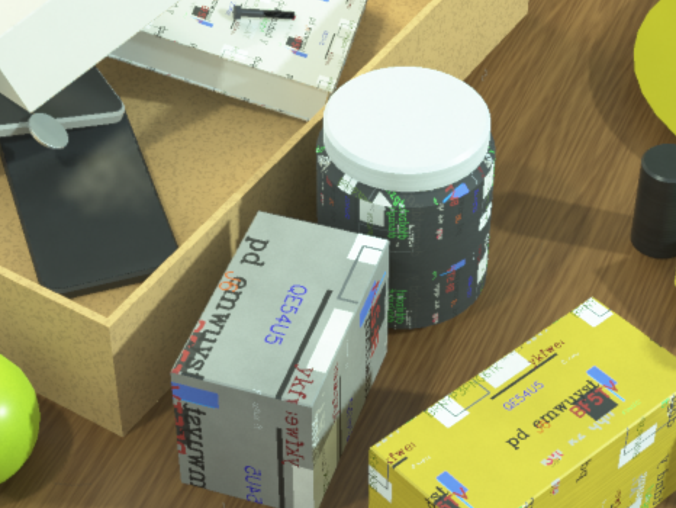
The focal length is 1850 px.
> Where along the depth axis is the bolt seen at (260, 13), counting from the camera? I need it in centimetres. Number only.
104.1
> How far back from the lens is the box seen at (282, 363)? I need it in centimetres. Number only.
80.6
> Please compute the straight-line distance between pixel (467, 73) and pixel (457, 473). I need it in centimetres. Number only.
37.1
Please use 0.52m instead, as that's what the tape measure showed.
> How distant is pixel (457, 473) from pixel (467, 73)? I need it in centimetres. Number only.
52
